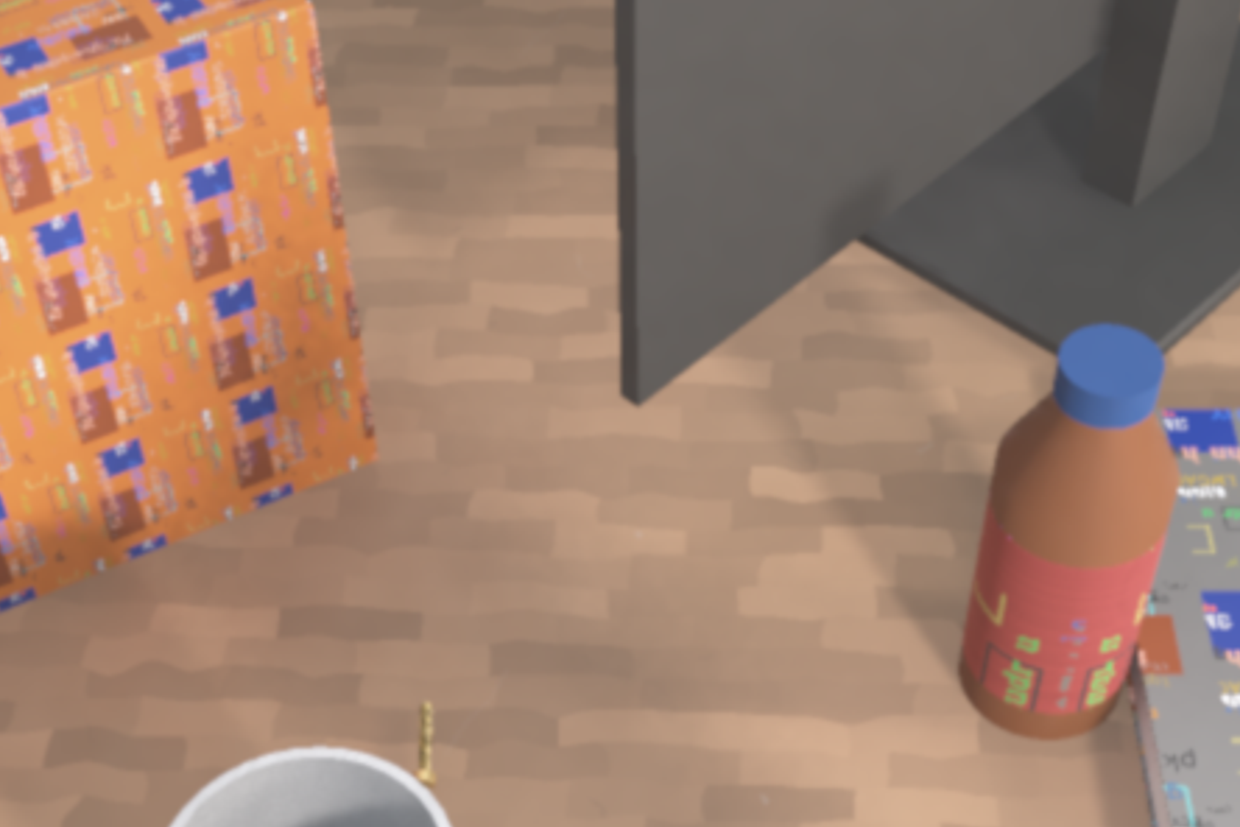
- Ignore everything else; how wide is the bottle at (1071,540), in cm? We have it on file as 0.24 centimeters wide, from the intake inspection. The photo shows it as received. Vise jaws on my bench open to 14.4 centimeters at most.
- It looks closer to 5.3 centimeters, so I'd double-check that 0.24 centimeters.
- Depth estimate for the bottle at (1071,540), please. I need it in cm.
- 64 centimeters
